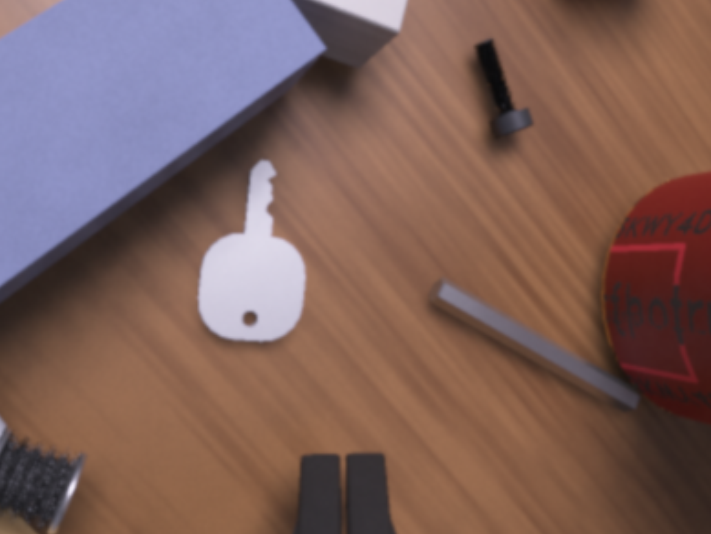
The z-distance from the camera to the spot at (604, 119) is 20 cm.
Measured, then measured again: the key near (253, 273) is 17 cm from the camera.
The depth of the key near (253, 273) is 17 cm.
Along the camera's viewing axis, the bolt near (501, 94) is 19 cm out.
